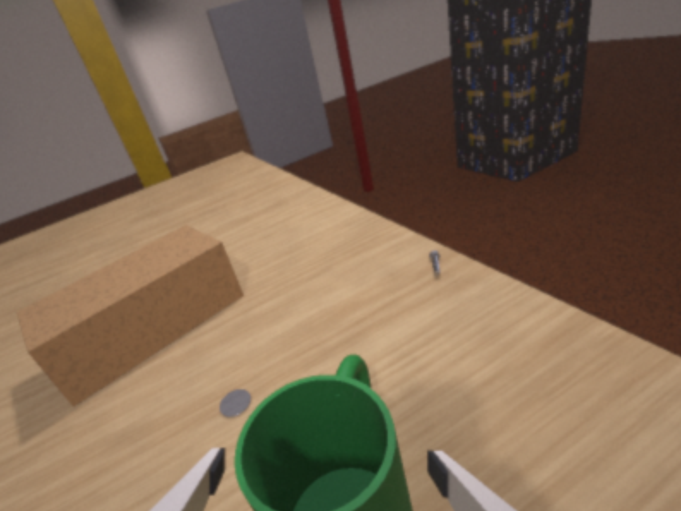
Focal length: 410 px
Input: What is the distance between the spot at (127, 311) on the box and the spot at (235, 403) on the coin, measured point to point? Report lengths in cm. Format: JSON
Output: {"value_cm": 12.9}
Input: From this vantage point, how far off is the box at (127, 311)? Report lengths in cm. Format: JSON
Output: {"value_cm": 33.4}
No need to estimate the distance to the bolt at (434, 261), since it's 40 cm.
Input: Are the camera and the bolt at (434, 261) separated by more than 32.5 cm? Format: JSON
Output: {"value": true}
